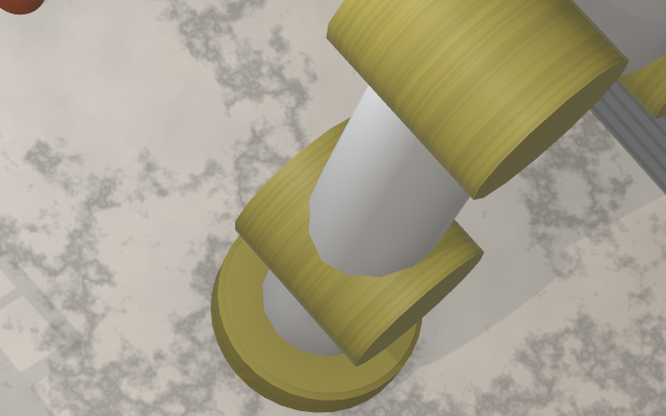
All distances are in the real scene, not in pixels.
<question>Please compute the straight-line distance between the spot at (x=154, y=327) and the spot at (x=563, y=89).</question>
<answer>49.2 centimetres</answer>
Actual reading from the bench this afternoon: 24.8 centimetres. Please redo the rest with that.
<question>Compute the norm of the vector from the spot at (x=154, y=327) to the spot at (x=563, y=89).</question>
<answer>24.8 centimetres</answer>
